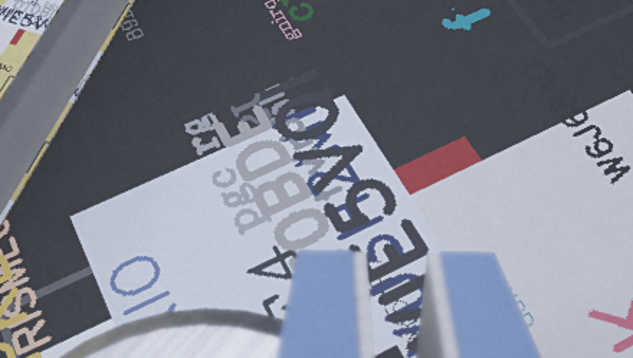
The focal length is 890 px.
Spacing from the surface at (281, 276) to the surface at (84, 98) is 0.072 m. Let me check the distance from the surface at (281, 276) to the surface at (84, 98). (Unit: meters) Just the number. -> 0.072
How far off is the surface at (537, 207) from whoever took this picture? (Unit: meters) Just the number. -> 0.211
